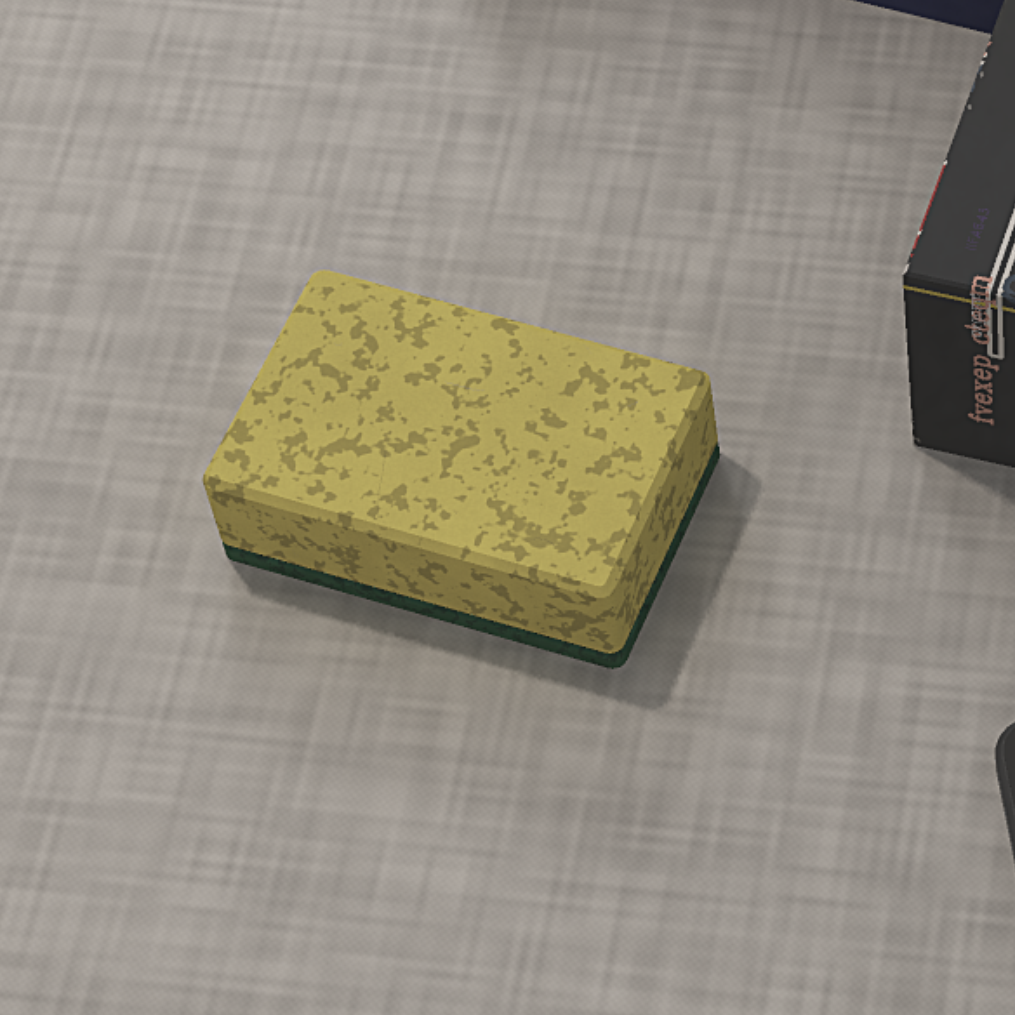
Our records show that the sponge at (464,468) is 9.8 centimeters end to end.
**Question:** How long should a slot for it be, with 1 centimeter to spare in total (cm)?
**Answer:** 10.8

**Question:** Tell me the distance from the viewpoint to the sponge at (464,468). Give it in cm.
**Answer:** 87.5

